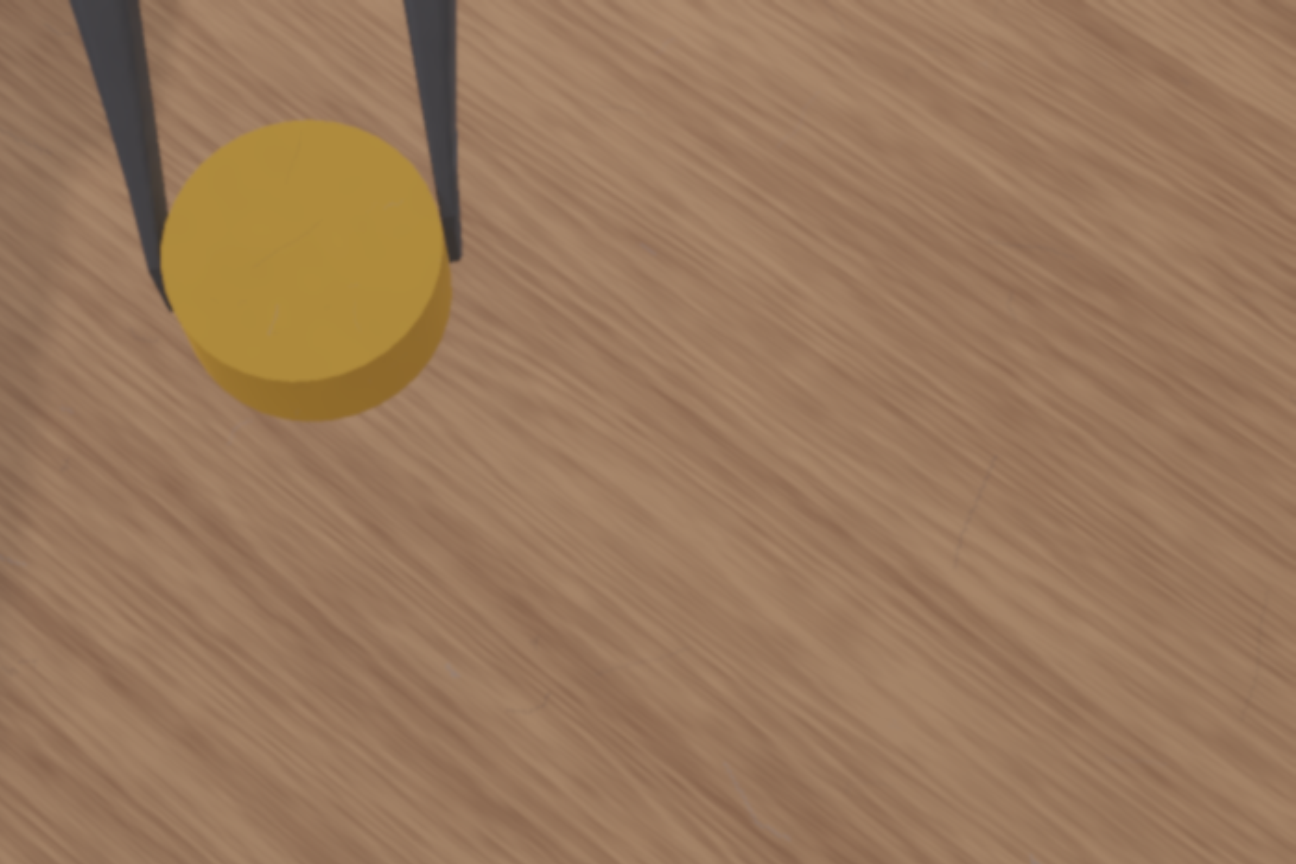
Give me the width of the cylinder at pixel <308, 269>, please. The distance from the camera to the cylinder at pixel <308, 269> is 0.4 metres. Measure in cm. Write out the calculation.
Depth ≈ 40.0 cm (from the question)
Opposite edges: (182, 325), (437, 215)
Size in pixels = √((437 − 182)² + (325 − 215)²) = 278 px
Focal length ≈ 2470 px
Actual size = depth × size in pixels / focal length = 40.0 × 278 / 2470 = 4.5 cm
